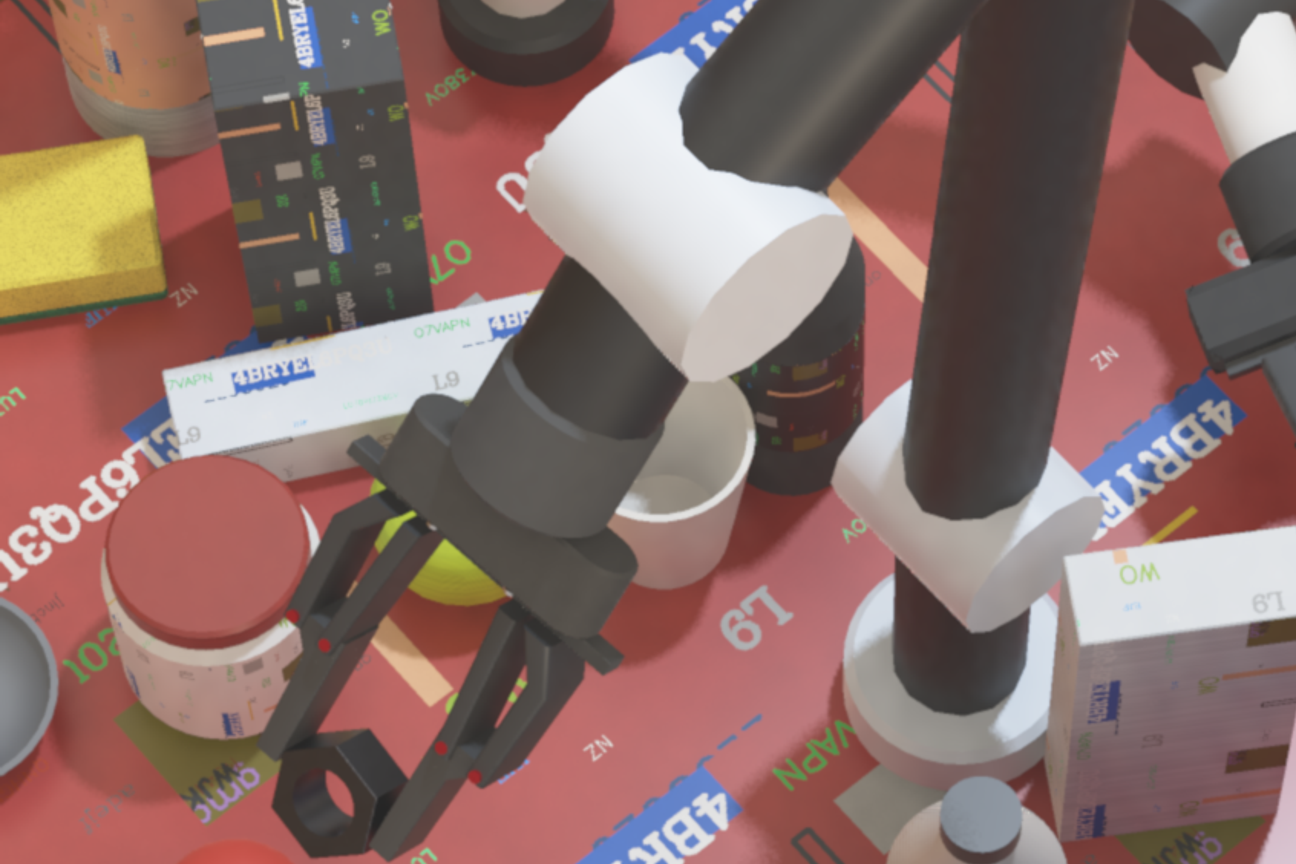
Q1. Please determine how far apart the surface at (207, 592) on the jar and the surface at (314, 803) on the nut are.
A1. Roughly 0.31 m.

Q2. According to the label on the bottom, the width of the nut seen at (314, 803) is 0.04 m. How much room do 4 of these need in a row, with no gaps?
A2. That comes to 0.16 m.

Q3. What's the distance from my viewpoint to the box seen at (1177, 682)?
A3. 1.93 m from the camera.

